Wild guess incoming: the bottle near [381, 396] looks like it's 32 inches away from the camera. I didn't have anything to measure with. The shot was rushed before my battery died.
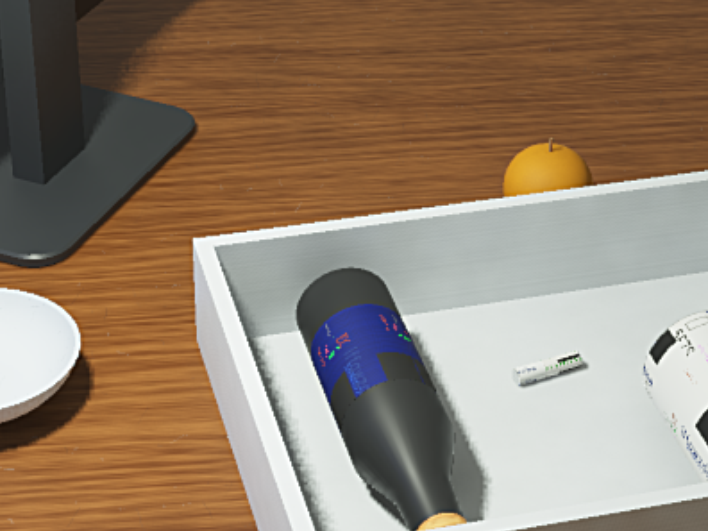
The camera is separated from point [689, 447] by 46 inches.
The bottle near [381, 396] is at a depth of 46 inches.
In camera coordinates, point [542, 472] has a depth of 47 inches.
